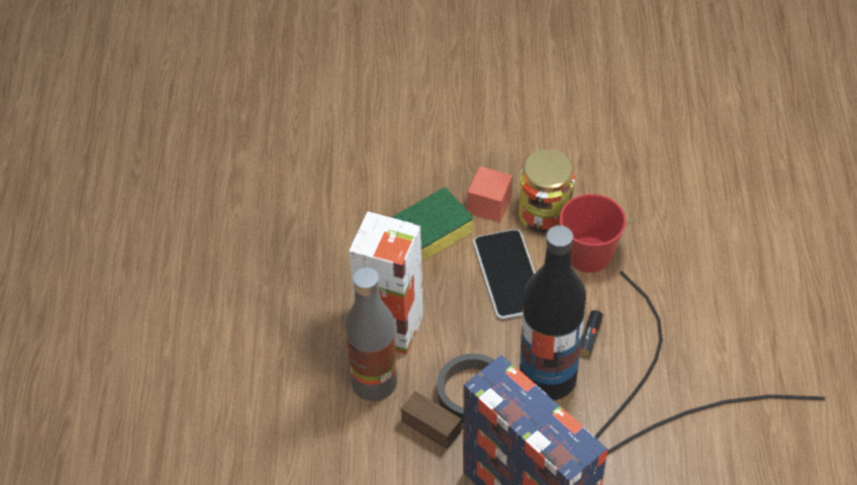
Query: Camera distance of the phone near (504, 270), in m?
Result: 2.16 meters
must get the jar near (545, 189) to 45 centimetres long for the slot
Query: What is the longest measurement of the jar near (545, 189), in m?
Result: 0.12 meters
